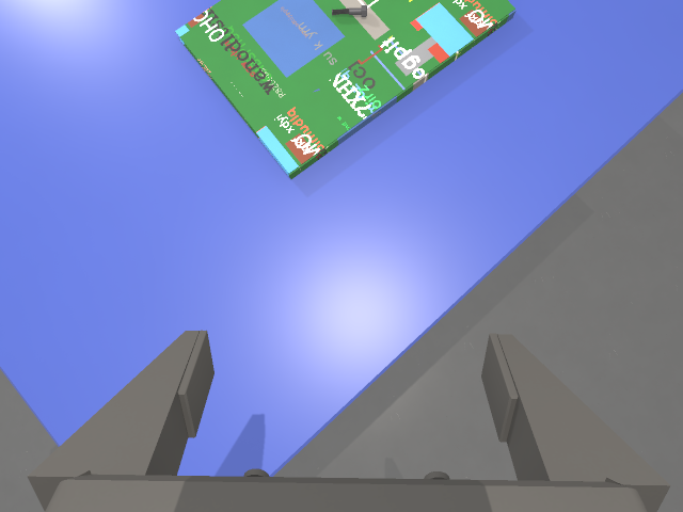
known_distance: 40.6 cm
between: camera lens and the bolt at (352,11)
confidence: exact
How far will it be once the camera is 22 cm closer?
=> 18.6 cm
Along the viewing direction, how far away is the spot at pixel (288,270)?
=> About 38.2 cm
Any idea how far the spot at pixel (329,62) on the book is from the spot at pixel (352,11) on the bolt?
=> About 4.3 cm
